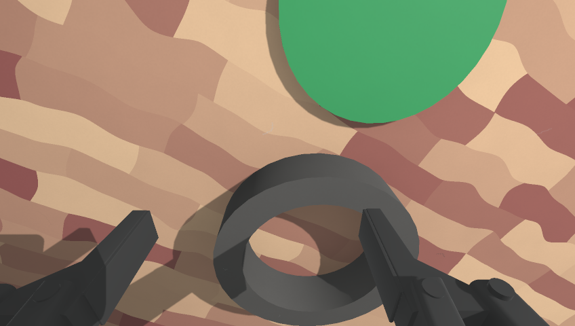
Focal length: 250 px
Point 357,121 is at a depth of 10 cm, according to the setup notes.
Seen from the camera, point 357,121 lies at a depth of 10 cm.
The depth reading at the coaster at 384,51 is 8.5 cm.
